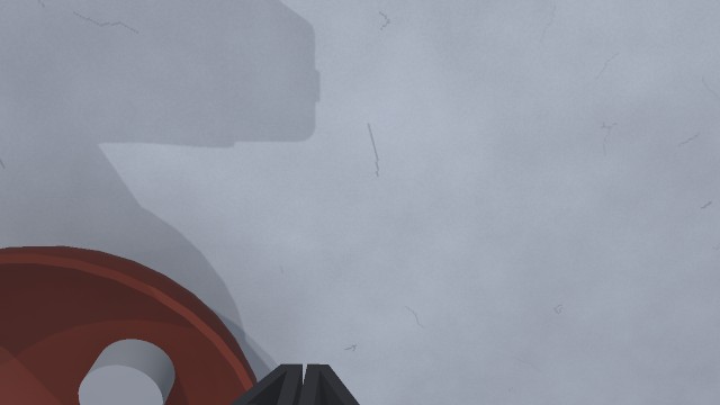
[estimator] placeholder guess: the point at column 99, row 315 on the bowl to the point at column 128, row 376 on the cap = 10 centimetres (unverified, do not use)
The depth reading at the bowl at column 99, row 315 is 21 centimetres.
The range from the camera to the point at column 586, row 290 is 21.8 centimetres.
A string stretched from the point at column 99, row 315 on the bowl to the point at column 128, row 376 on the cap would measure 2.7 centimetres.
